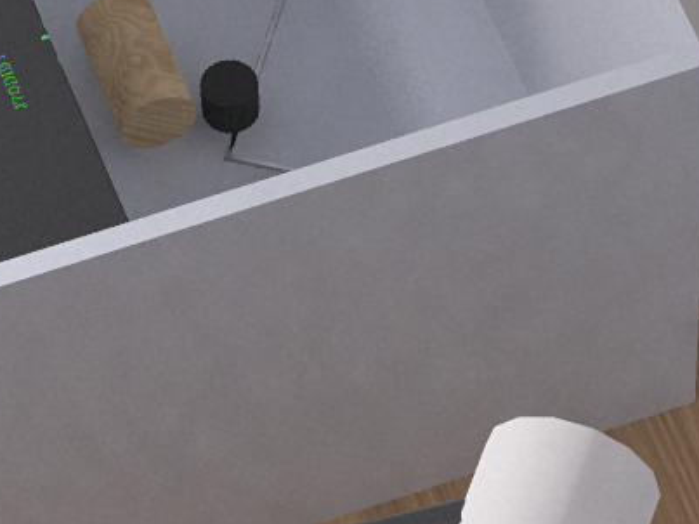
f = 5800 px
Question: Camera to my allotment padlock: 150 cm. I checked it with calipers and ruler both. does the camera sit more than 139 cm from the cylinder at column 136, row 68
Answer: yes

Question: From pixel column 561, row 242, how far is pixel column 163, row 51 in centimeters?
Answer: 25

